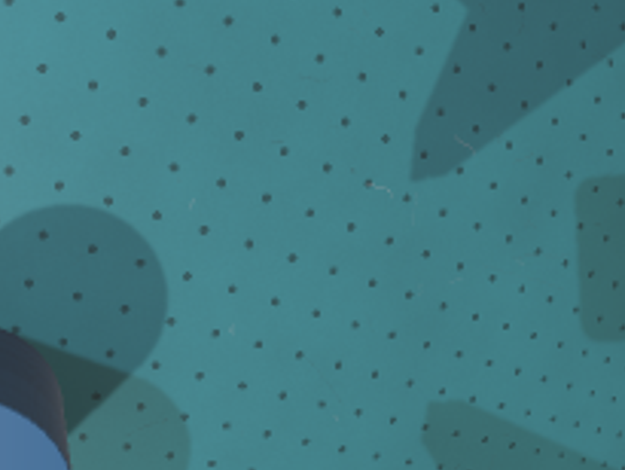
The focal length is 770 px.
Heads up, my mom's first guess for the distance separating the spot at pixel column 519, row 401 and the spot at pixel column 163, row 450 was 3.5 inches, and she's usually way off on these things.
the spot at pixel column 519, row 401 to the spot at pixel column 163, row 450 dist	3.7 inches.
